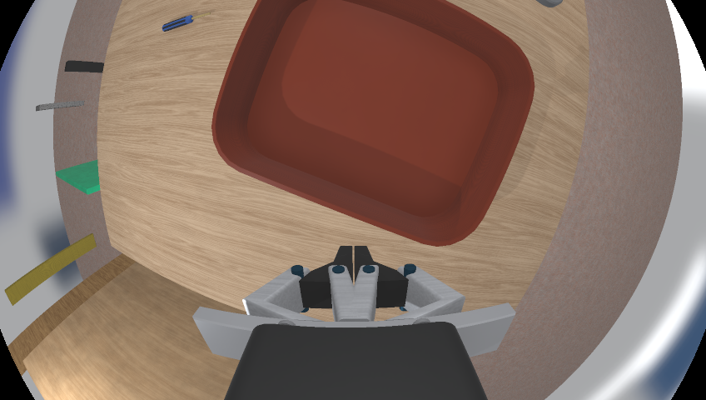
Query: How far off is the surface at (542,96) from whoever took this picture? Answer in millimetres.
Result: ~248 millimeters.
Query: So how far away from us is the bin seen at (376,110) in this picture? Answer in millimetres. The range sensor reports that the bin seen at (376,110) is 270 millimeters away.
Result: 270 millimeters.
